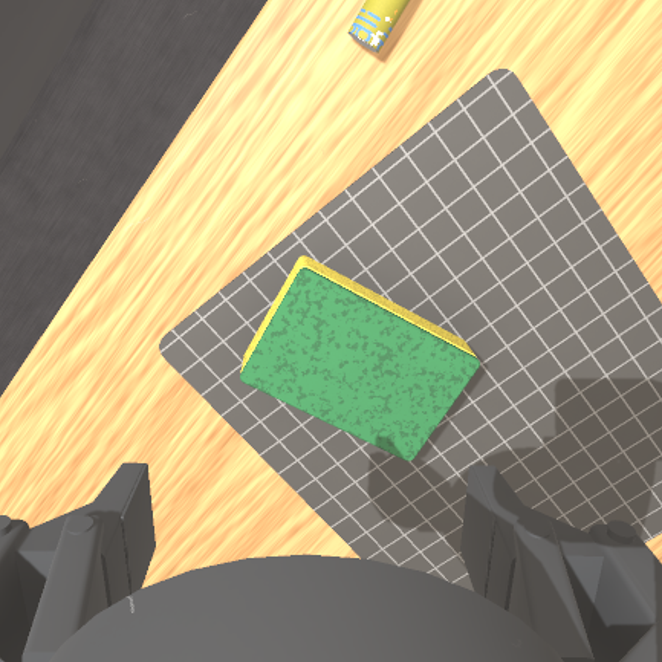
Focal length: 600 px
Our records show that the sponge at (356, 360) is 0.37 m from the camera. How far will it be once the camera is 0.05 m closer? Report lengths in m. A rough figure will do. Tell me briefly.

It works out to 0.32 m.

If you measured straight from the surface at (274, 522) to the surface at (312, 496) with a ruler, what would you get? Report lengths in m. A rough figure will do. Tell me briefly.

0.04 m

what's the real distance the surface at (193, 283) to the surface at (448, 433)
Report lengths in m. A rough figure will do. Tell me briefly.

0.21 m

